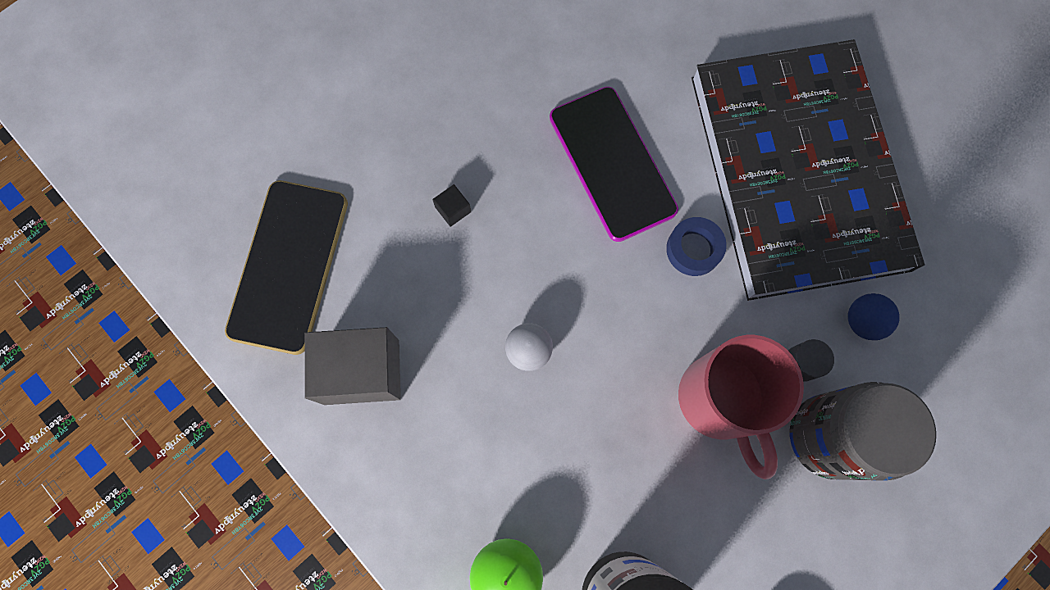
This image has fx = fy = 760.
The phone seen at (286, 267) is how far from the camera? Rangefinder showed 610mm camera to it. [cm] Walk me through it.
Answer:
Depth ≈ 61.0 cm (as stated)
There's nothing to calculate: the depth is 61.0 cm.
